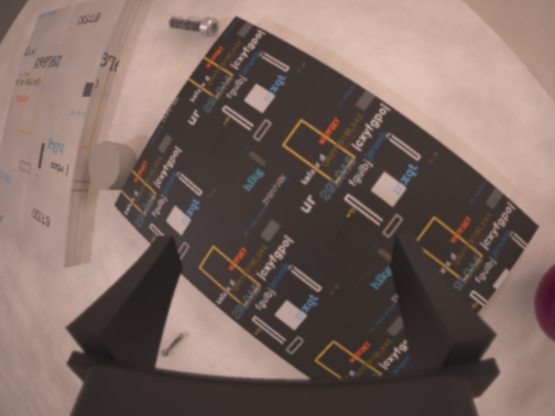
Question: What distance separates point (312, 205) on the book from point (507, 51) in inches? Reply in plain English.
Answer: The segment joining point (312, 205) on the book and point (507, 51) has a length of 6.8 inches.

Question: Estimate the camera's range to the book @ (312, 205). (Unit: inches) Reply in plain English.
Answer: The range from the camera to the book @ (312, 205) is 7.1 inches.

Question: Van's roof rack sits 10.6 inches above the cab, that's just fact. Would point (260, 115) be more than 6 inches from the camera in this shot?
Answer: Yes.

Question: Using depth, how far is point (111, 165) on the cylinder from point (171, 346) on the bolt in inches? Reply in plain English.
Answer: The vector from point (111, 165) on the cylinder to point (171, 346) on the bolt has a length of 5.7 inches.

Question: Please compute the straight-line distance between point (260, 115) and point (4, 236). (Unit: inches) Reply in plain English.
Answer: Point (260, 115) and point (4, 236) are 14.5 inches apart.

